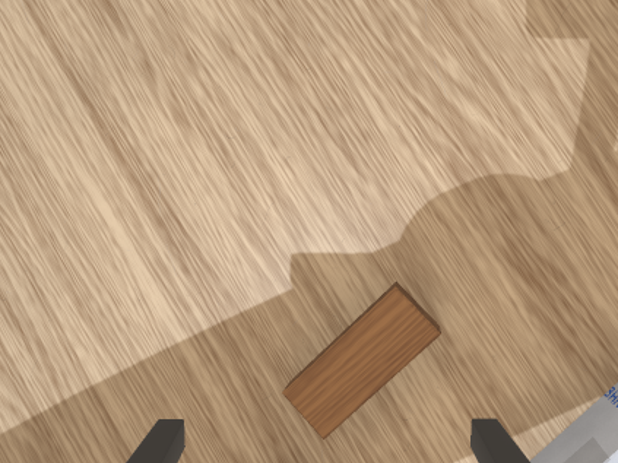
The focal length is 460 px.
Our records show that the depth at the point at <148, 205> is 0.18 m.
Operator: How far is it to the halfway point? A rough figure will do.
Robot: 0.09 m
